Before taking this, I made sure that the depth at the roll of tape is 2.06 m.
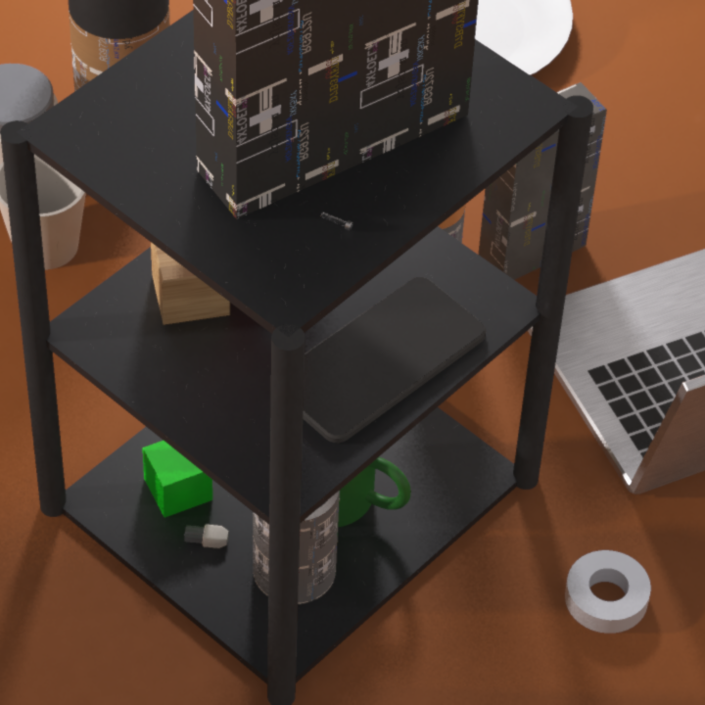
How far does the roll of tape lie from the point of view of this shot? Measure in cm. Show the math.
Depth = 206.0 cm (your figure)
No estimate is needed, so the answer is 206.0 cm.
